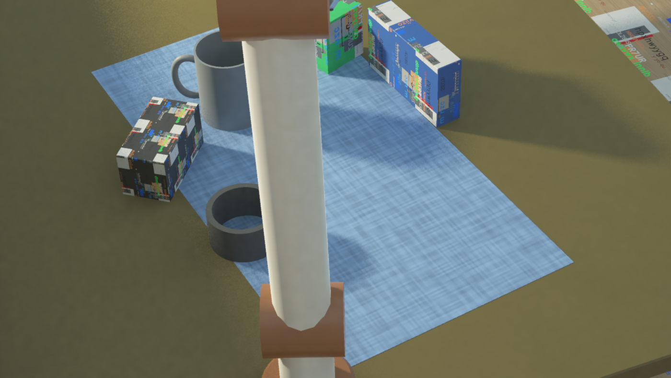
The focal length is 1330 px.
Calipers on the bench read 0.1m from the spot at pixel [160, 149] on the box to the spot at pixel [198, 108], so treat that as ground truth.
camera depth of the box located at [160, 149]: 1.7m.
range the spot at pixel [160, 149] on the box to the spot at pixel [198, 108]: 0.1m.
